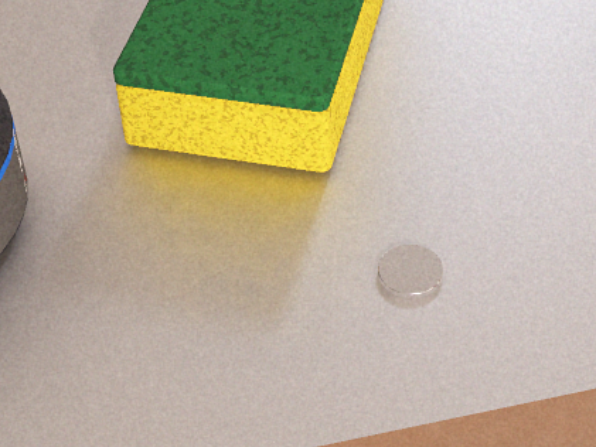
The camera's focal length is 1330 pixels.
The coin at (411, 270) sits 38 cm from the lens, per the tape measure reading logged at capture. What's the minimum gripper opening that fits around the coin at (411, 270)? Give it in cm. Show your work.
Depth = 38.0 cm (your figure)
Edges: (378, 271), (442, 271)
Span in pixels = 442 - 378 = 64 px
True span = depth * span in pixels / focal length = 38.0 * 64 / 1330 = 1.8 cm
